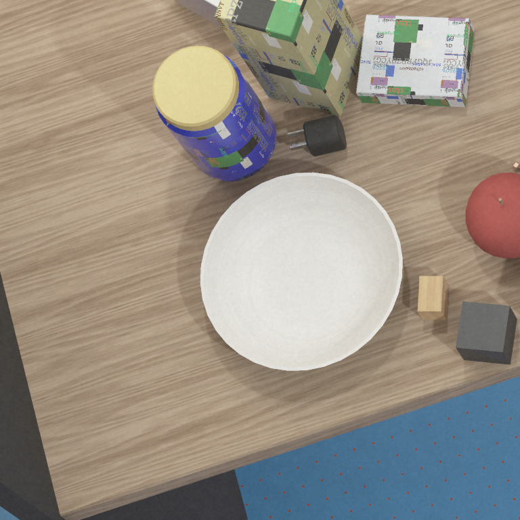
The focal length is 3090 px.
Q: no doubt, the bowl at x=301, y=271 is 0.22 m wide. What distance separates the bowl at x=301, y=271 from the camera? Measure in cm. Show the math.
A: Actual size: about 22.0 cm (your figure)
Endpoints: (222, 337), (381, 205)
Apparent size = sqrt((381 - 222)^2 + (337 - 205)^2) = 207 px
Depth = focal length * actual size / apparent size = 3090 * 22.0 / 207 = 328.4 cm
